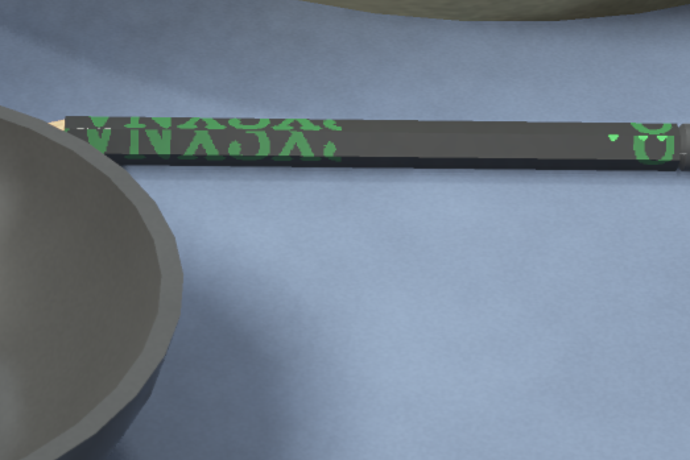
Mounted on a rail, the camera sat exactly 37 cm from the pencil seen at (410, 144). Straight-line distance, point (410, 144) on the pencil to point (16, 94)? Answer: 6.1 cm
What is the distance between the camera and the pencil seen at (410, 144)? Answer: 37 cm
